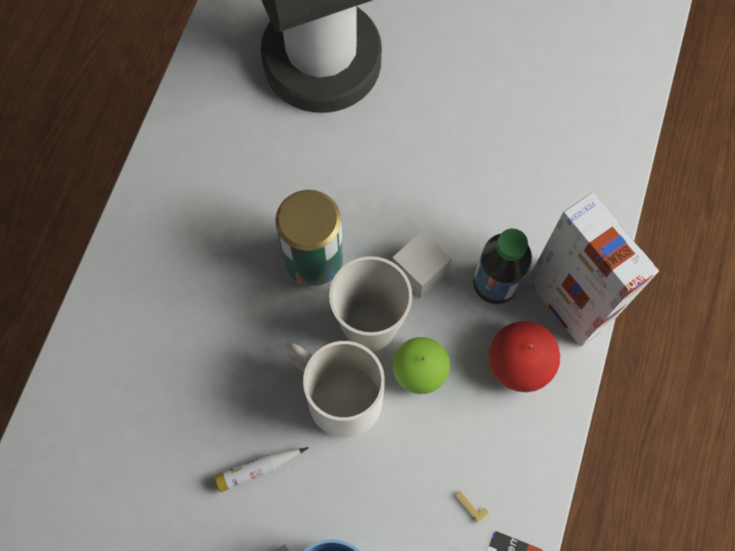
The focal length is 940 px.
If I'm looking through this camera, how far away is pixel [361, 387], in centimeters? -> 100 cm
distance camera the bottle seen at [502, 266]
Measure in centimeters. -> 94 cm
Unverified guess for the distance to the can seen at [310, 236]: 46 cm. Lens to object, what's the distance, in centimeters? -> 93 cm
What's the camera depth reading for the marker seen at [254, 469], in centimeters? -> 96 cm
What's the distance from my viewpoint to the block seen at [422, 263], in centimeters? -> 100 cm
